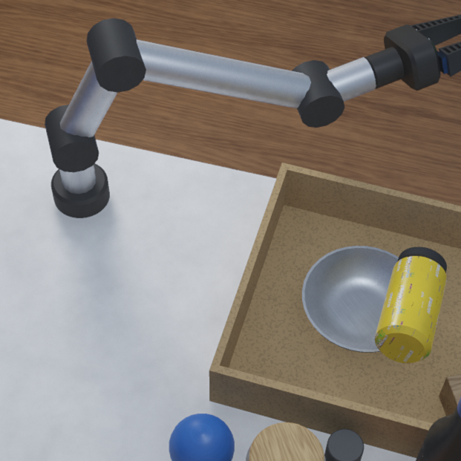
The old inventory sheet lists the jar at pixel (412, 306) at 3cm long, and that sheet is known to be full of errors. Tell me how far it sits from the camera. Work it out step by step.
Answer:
Physical size ≈ 13.9 cm
Edge pixels: (398, 362), (426, 248)
Size in the image = √((426 − 398)² + (362 − 248)²) = 117 px
Focal length ≈ 1020 px
Depth = focal length × physical size / size in the image = 1020 × 13.9 / 117 = 121.2 cm
